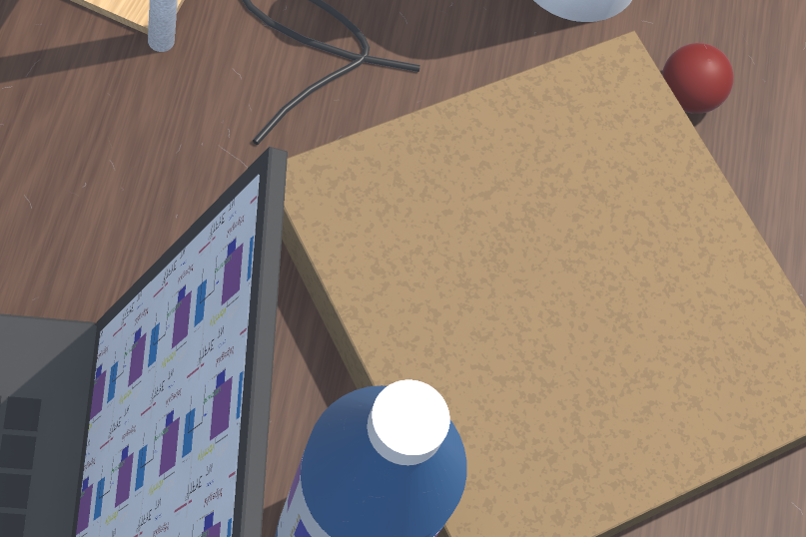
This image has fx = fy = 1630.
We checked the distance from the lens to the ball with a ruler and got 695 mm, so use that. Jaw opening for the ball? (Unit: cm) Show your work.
Depth: about 69.5 cm (from the question)
Opposite edges: (673, 93), (727, 59)
Size in the image = sqrt((727 - 673)^2 + (93 - 59)^2) = 64 px
Actual size = depth * size in the image / focal length = 69.5 * 64 / 1630 = 2.7 cm
